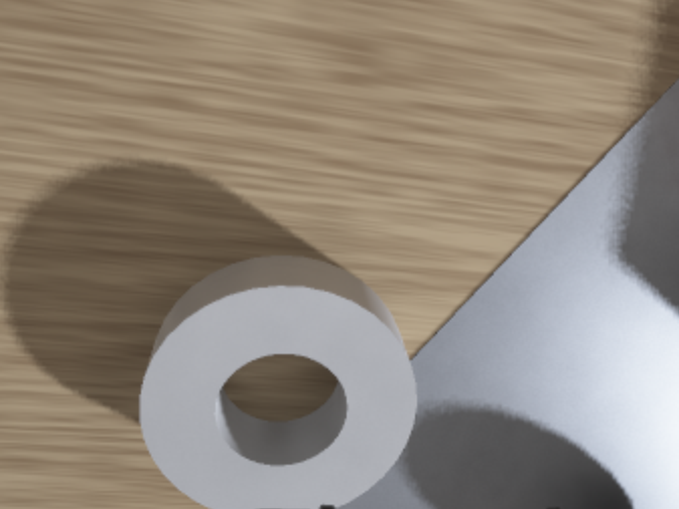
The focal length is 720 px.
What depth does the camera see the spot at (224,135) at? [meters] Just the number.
0.17
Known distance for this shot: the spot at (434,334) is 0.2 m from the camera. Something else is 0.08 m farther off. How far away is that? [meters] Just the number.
0.28
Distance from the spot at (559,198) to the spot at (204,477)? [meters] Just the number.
0.117
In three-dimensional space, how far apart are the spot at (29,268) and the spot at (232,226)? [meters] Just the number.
0.051
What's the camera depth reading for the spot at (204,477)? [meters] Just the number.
0.186
